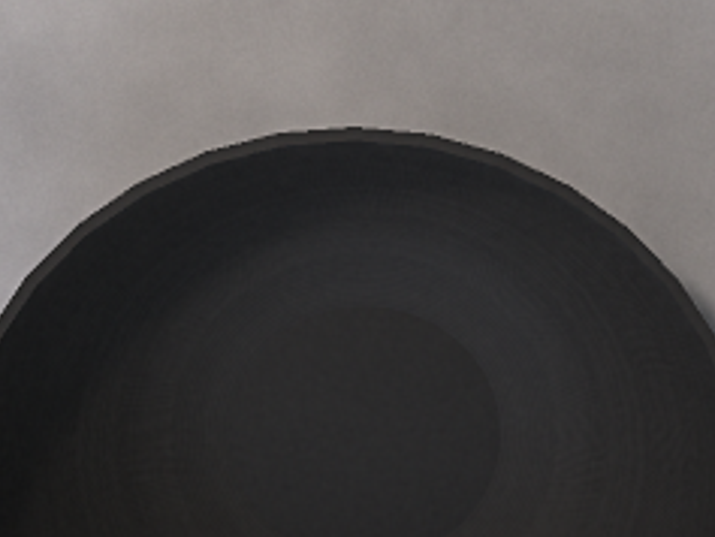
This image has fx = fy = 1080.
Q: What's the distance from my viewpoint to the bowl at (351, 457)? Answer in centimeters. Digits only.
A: 31.6
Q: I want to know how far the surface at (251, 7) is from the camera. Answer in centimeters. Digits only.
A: 29
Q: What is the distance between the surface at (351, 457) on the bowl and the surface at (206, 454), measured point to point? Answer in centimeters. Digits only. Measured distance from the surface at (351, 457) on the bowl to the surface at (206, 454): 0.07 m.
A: 7
